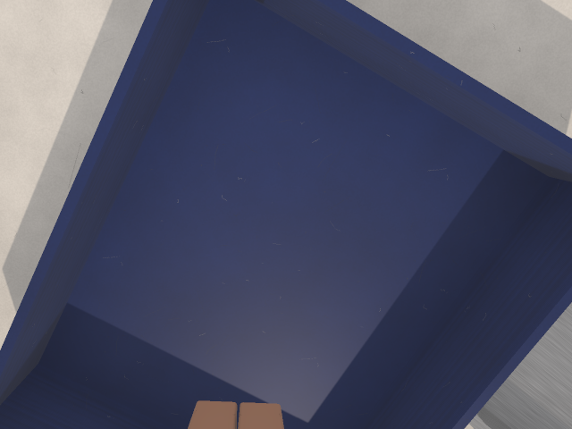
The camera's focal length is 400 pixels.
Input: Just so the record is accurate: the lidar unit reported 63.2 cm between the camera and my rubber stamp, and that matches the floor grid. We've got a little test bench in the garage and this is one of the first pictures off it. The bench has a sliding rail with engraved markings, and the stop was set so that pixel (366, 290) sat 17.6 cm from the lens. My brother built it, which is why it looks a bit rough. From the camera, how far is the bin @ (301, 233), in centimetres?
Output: 16.8
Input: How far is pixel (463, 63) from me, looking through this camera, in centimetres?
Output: 15.7
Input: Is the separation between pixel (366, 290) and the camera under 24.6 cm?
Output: Yes.
